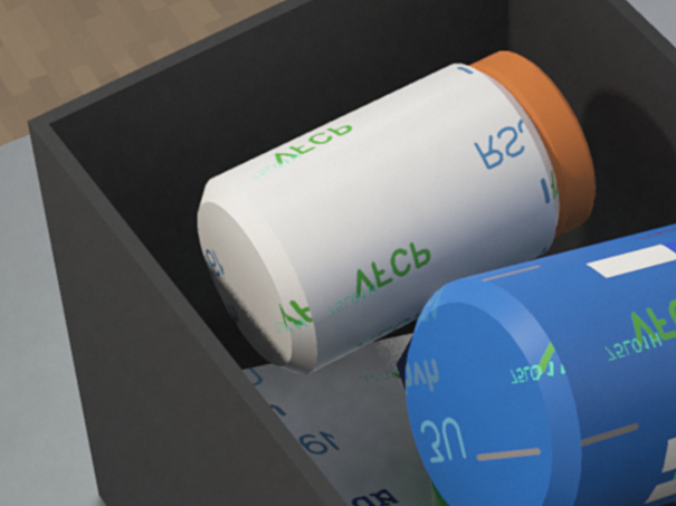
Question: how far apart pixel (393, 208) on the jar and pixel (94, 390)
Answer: 0.177m

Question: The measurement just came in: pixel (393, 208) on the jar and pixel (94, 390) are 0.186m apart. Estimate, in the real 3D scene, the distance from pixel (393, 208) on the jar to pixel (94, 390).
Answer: 0.186m

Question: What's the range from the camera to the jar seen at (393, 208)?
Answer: 0.864m

